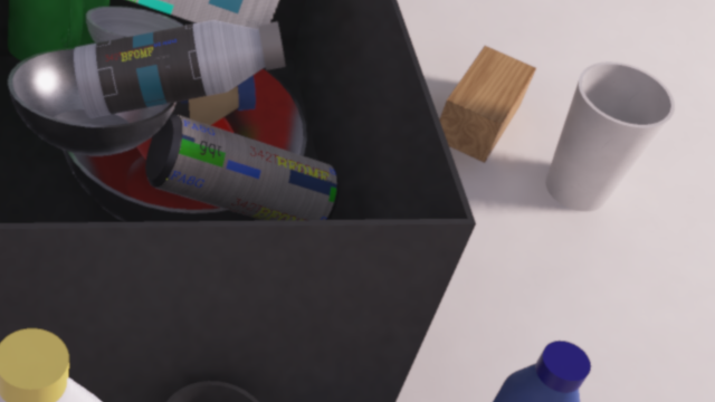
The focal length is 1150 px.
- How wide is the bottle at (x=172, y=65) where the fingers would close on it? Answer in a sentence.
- The width of the bottle at (x=172, y=65) is 4.8 centimetres.
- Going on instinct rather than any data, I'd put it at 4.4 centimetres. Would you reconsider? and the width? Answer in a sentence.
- Measured across, the bottle at (x=172, y=65) comes to 4.8 centimetres.
